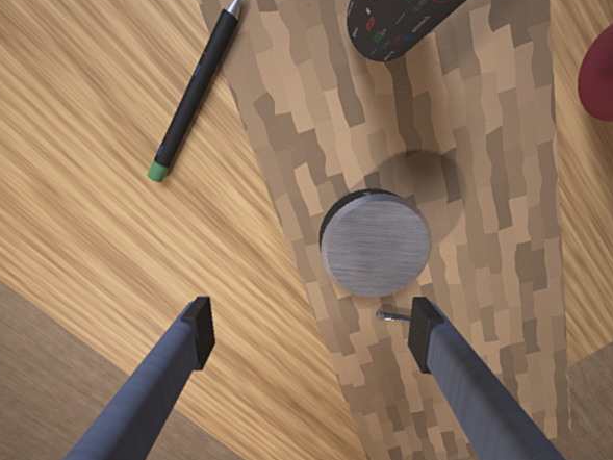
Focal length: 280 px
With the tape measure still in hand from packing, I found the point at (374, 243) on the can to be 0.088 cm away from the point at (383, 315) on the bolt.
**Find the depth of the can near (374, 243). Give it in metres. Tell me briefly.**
It's about 0.209 metres away.

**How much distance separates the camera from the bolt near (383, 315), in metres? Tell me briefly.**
About 0.258 metres.

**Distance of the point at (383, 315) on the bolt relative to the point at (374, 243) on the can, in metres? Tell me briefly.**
That 0.088 cm doesn't fit this picture. I'd estimate 0.088 metres.

